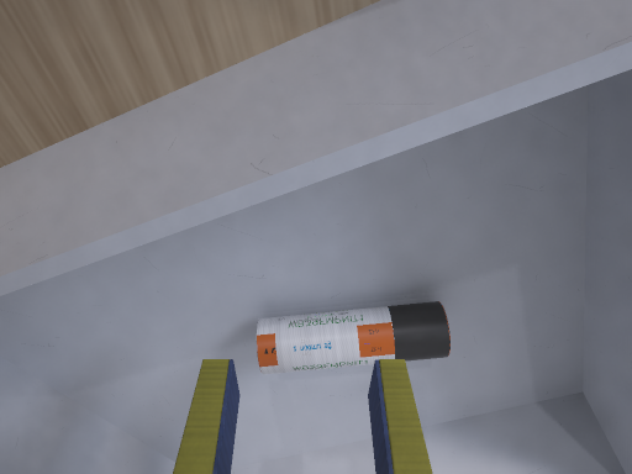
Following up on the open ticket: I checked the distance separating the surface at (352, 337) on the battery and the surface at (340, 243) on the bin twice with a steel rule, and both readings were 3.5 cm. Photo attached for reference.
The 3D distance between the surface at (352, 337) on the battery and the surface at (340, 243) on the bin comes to 3.5 cm.
